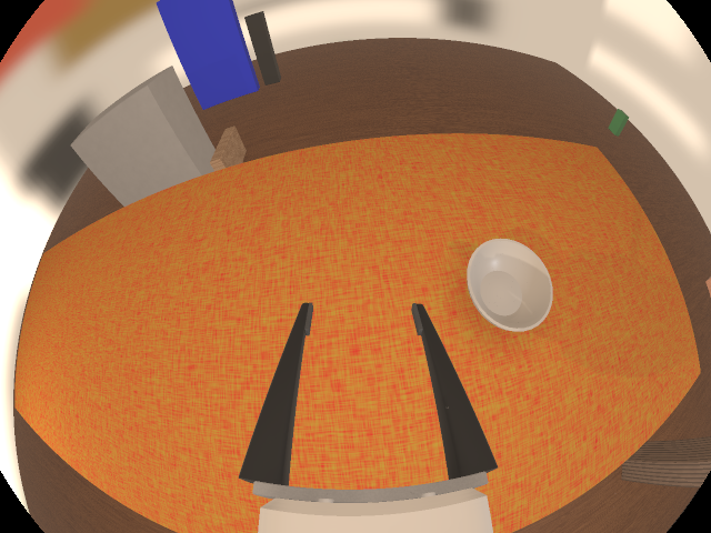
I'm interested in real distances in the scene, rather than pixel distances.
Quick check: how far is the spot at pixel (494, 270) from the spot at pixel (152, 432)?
44.9 cm
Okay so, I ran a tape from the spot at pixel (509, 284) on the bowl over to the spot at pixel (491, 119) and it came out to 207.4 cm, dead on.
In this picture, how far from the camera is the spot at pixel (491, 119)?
164.4 cm
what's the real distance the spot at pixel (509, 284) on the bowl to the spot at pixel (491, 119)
207.4 cm
